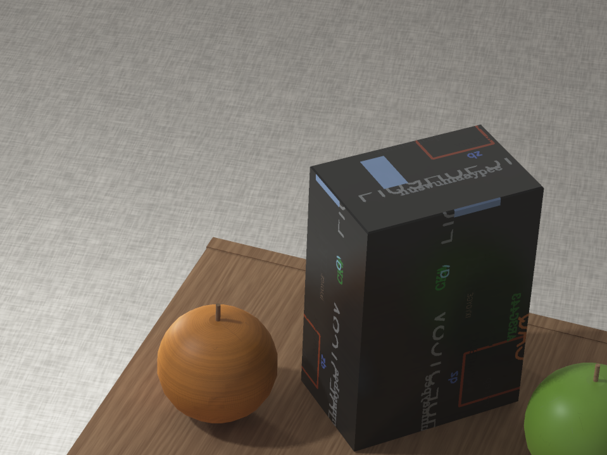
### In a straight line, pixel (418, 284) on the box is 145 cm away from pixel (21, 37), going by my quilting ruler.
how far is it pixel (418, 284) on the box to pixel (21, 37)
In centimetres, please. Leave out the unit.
145

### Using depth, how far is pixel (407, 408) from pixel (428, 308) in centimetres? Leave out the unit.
6.5

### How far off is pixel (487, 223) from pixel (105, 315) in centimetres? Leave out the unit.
100.4

